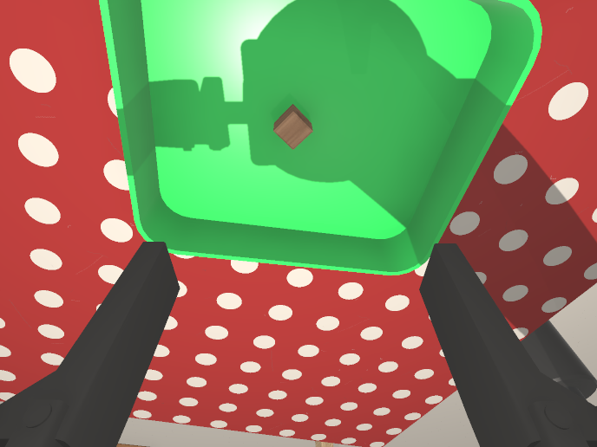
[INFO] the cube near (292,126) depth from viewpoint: 19.9cm
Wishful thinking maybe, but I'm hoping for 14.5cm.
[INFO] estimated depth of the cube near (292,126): 19.9cm
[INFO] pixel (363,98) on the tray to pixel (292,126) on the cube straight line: 5cm
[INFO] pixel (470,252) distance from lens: 29.1cm
